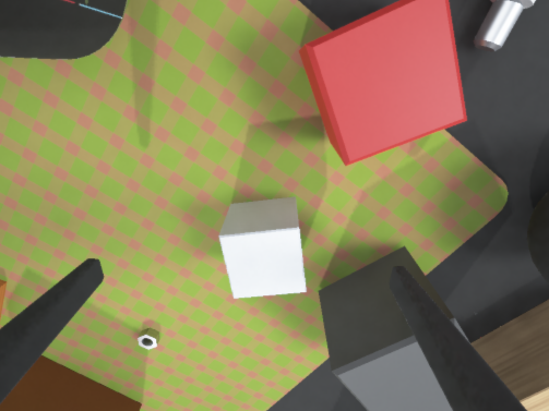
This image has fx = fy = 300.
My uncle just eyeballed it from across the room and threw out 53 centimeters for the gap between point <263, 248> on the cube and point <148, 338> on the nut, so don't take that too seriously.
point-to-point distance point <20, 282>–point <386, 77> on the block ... 19 centimeters
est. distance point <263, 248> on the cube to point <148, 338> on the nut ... 11 centimeters
